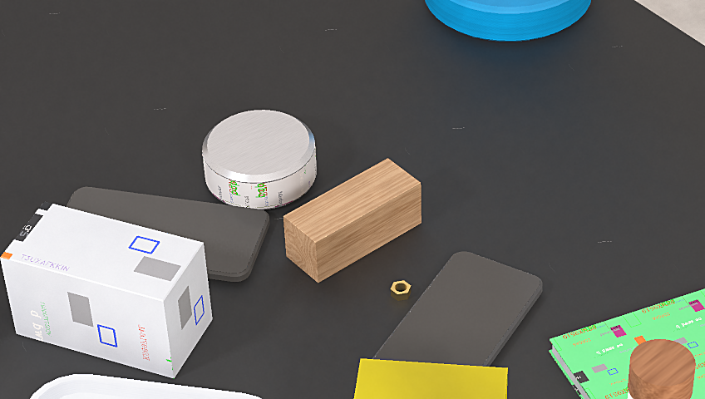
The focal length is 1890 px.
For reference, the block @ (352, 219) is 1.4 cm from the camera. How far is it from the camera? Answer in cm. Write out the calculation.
1.4 cm can't be right, so I'll go by the picture.
Actual size ≈ 10.9 cm
Opposite edges: (288, 256), (418, 182)
Size in pixels = √((418 − 288)² + (256 − 182)²) = 150 px
Depth = focal length × actual size ÷ size in pixels = 1890 × 10.9 ÷ 150 = 137.3 cm
